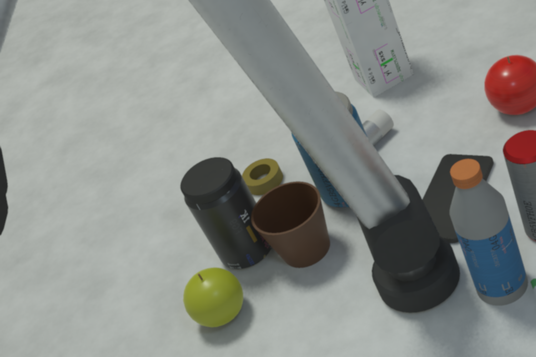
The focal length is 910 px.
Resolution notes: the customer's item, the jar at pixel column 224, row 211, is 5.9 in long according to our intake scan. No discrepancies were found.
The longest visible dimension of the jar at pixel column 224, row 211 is 5.9 in.
